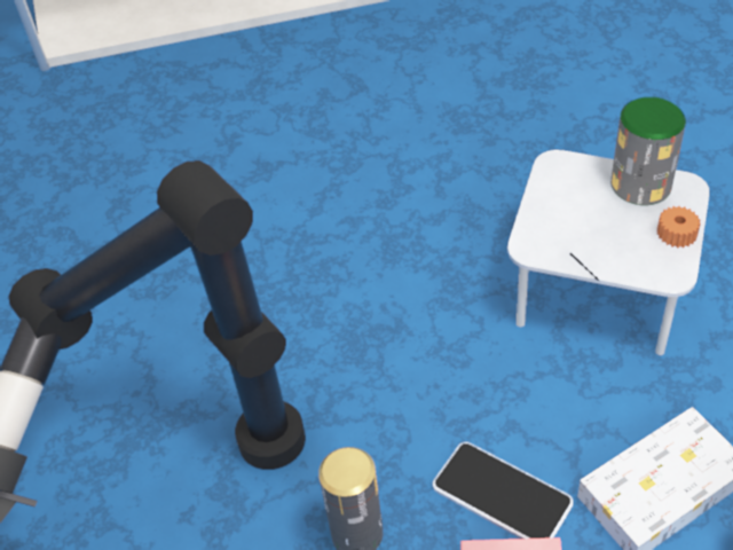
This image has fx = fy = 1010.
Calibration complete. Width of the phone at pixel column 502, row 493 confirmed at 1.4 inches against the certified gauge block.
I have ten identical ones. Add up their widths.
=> 14 inches
